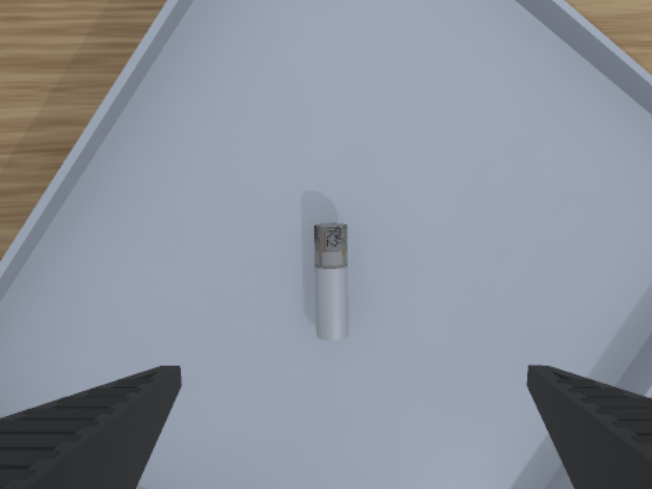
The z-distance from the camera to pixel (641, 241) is 10.1 inches.
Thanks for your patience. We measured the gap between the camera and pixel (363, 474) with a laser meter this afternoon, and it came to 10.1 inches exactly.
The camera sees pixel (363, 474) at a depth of 10.1 inches.
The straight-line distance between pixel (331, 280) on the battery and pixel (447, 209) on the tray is 2.5 inches.
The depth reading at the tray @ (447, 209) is 9.5 inches.
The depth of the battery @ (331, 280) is 8.9 inches.
